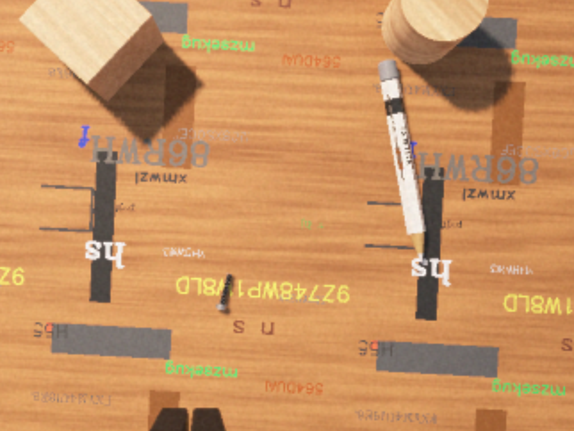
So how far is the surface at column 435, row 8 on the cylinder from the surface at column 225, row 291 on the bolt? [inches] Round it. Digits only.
7
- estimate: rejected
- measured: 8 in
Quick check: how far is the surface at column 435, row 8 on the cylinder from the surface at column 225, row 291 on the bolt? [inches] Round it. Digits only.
8
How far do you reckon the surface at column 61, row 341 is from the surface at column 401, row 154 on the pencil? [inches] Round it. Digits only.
10
